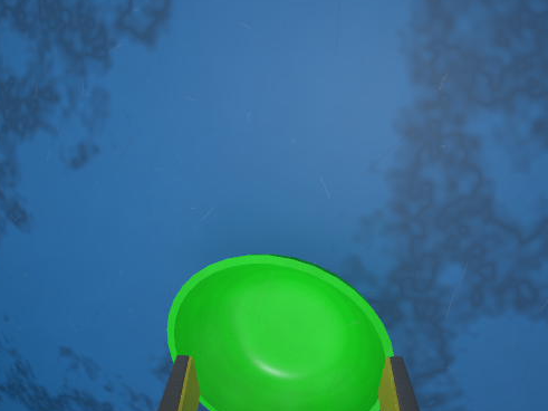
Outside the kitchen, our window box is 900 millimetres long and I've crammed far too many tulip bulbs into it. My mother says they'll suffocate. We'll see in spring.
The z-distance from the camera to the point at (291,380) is 188 millimetres.
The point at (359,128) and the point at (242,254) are 67 millimetres apart.
